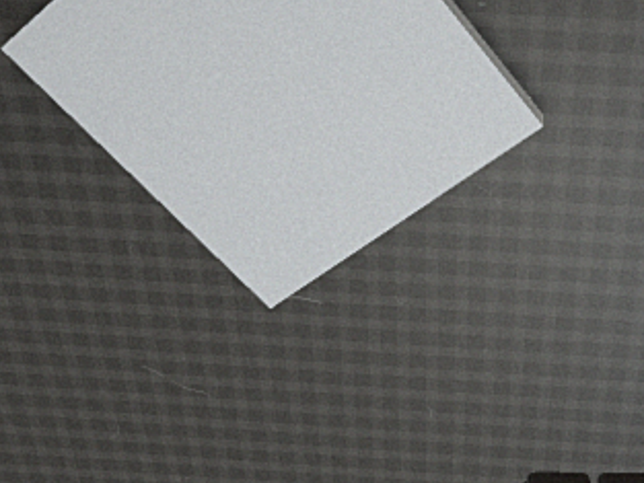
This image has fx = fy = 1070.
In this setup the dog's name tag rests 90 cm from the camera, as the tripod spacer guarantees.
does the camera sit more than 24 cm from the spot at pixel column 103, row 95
Yes
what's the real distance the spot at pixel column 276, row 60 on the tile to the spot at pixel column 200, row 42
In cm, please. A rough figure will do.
2
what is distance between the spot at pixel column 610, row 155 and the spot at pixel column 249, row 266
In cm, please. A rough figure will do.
11
